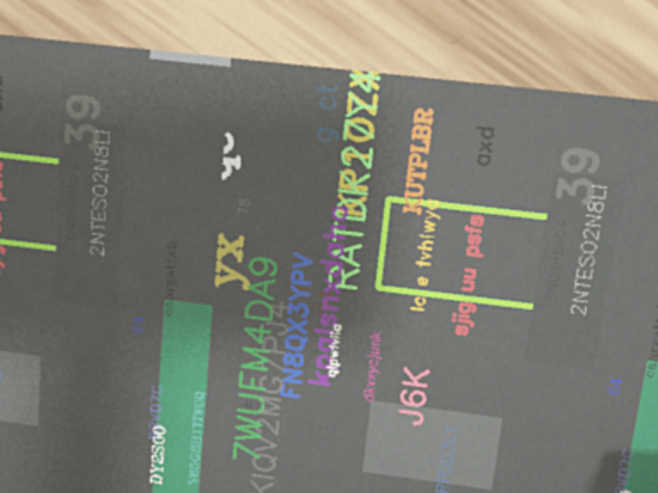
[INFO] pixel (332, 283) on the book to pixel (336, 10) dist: 0.048 m.
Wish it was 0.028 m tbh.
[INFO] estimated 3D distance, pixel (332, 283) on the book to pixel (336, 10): 0.048 m.
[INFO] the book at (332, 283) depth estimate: 0.115 m.
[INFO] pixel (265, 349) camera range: 0.118 m.
